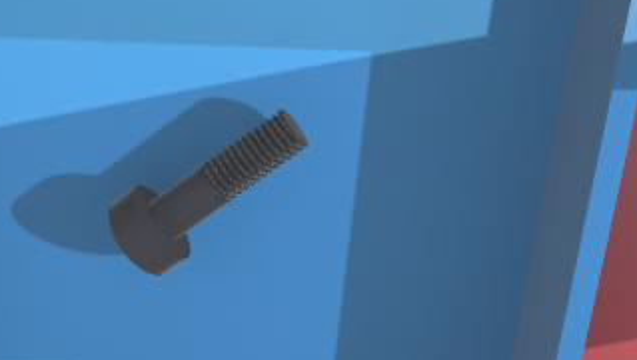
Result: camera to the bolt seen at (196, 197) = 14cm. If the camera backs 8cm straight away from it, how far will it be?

22cm

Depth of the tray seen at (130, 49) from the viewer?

14.5cm

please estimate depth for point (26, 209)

15.3cm

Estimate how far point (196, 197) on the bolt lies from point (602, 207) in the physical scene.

6.5cm

